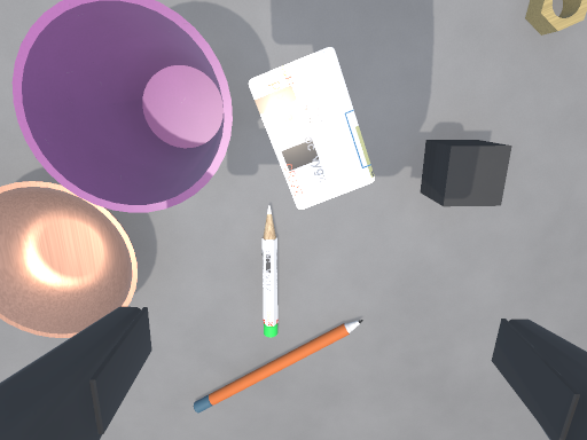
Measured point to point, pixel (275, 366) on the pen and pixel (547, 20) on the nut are 0.27m apart.
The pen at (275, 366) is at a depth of 0.27m.
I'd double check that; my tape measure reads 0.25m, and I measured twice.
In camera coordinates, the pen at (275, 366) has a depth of 0.25m.
